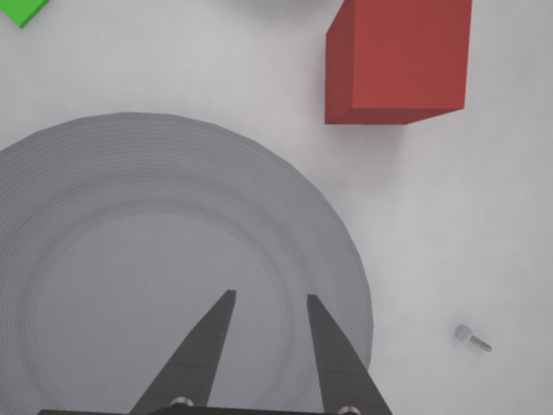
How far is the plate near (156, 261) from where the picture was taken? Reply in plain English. Looks like 157 millimeters.
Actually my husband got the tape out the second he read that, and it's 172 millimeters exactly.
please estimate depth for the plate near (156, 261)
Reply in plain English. From what you told me, 172 millimeters.
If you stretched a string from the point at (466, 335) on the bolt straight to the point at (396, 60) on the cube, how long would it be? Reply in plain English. It comes to 172 millimeters.
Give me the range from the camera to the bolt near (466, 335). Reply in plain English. That's 189 millimeters.
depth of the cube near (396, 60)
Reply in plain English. 123 millimeters from the camera.
